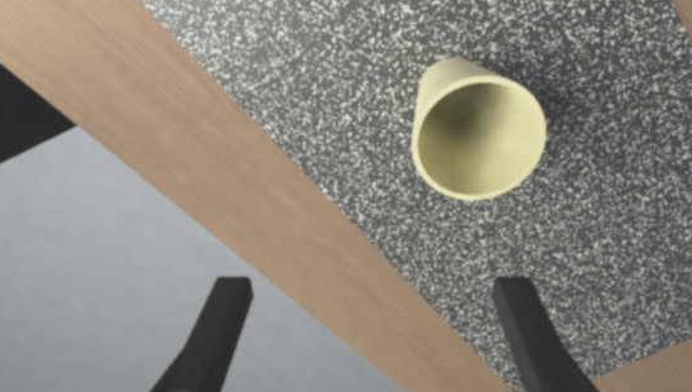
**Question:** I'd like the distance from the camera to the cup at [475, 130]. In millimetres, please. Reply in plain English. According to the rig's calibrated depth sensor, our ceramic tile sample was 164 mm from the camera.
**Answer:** It's 306 mm away.

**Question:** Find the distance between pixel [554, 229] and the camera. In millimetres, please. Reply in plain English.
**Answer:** The depth is 379 mm.

